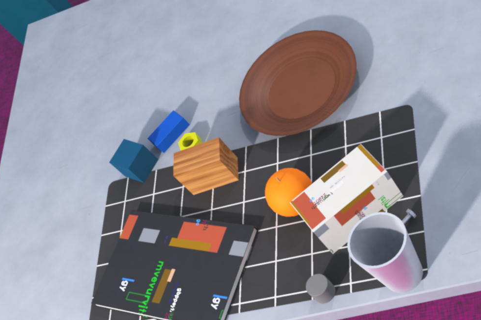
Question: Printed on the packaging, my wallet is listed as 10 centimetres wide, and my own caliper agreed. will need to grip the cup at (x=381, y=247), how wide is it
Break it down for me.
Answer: Distance ≈ 97.7 cm
Edge pixels: (371, 274), (406, 229)
Size in pixels = √((406 − 371)² + (274 − 229)²) = 57 px
Focal length ≈ 840 px
Physical size = distance × size in pixels / focal length = 97.7 × 57 / 840 = 6.6 cm
